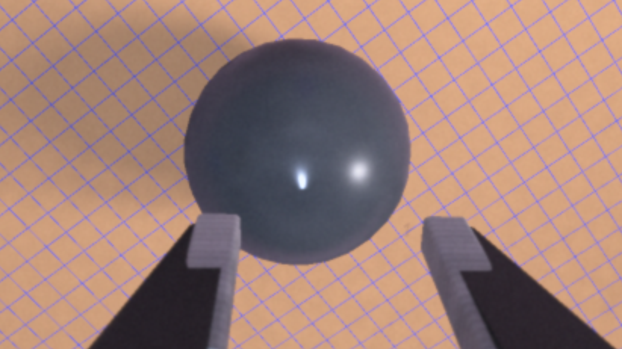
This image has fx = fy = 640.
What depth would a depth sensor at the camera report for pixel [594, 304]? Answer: The depth is 8.6 inches.
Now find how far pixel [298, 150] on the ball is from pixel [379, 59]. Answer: roughly 2.4 inches
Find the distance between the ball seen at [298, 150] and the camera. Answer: About 5.2 inches from the camera.
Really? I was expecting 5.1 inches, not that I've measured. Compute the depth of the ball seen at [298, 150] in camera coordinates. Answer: That's 5.2 inches.
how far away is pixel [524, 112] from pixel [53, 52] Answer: About 5.5 inches, straight-line.
